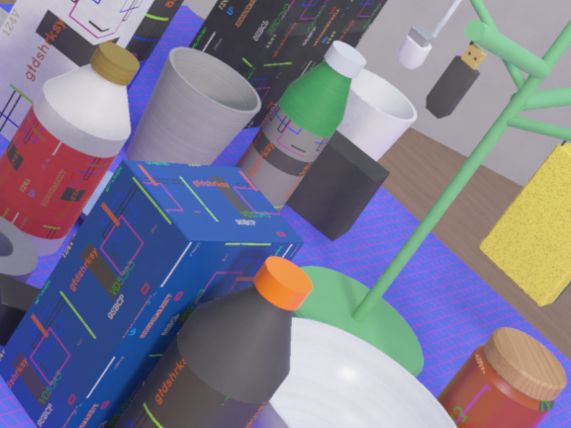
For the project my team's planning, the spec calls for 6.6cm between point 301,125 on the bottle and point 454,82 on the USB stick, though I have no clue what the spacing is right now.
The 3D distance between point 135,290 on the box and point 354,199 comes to 48.6cm.
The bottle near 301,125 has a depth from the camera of 133.3cm.
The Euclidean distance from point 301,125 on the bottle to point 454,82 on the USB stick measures 25.3cm.
